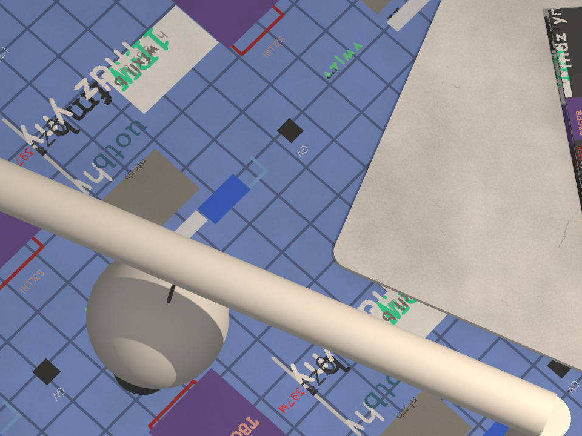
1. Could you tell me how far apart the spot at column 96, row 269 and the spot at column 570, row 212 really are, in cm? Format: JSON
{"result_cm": 23.9}
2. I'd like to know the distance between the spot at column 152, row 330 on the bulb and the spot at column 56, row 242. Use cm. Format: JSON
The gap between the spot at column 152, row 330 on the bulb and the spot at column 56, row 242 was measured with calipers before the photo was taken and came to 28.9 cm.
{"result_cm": 28.9}
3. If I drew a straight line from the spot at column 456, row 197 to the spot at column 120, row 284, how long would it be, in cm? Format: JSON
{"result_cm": 34.8}
